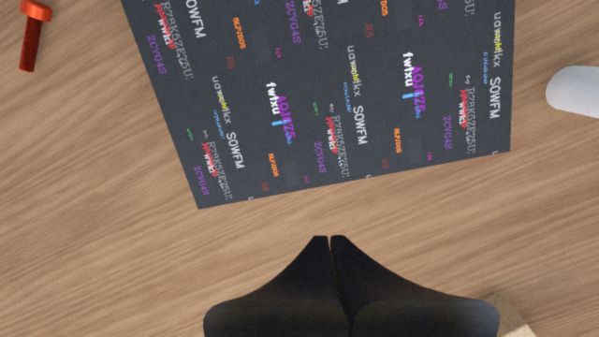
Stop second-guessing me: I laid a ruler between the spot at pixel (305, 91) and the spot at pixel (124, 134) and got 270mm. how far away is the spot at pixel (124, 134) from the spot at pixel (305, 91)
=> 270mm
